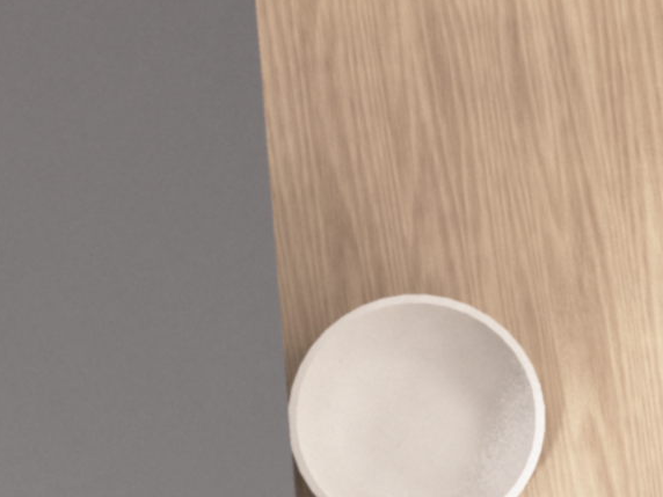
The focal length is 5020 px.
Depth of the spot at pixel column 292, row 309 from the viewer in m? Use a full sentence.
The depth of the spot at pixel column 292, row 309 is 1.86 m.
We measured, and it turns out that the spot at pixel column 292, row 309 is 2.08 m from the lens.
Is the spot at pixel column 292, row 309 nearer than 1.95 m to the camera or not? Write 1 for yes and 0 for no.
0
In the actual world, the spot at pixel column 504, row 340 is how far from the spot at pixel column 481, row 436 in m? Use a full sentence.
The Euclidean distance from the spot at pixel column 504, row 340 to the spot at pixel column 481, row 436 measures 0.04 m.
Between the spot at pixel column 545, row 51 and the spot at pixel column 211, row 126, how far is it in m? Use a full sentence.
Going straight from the spot at pixel column 211, row 126 to the spot at pixel column 545, row 51 covers 0.57 m.
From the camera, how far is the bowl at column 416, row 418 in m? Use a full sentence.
The bowl at column 416, row 418 sits 2.06 m from the camera.
